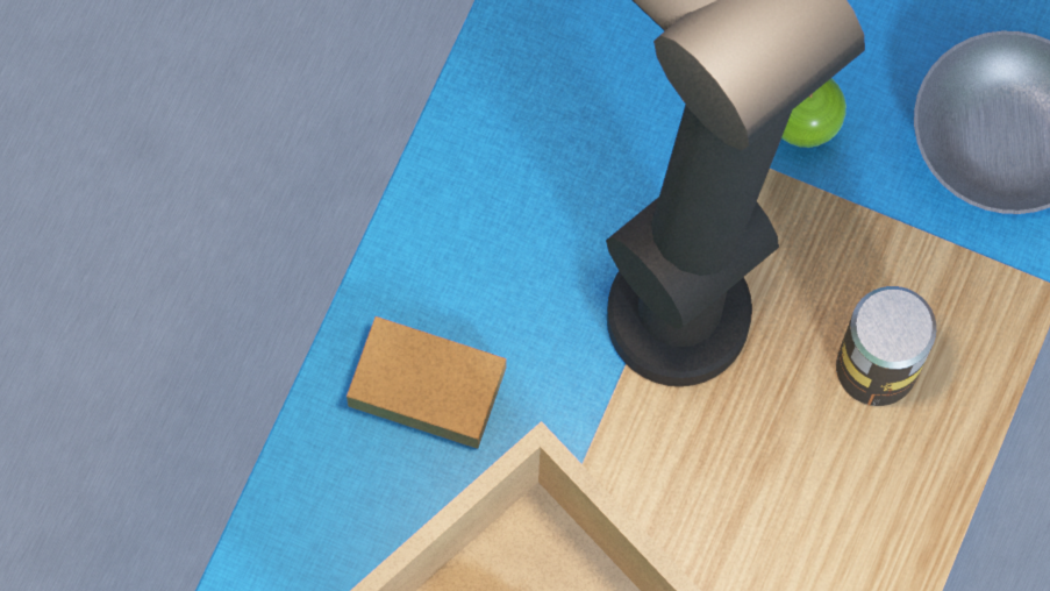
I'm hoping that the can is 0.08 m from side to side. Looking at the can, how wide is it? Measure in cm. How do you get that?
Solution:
Distance from the camera ≈ 252.0 cm
Endpoints: (847, 328), (924, 364)
Size in the image = √((924 − 847)² + (364 − 328)²) = 85 px
Focal length ≈ 3290 px
Physical size = distance from the camera × size in the image / focal length = 252.0 × 85 / 3290 = 6.5 cm
